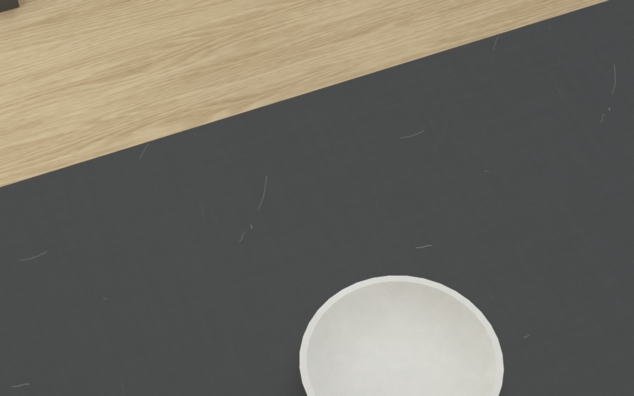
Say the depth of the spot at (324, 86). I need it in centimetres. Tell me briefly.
Around 164.4cm.
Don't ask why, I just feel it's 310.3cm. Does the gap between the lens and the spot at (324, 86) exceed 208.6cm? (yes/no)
No.
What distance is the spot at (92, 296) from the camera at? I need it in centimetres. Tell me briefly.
62.7cm.
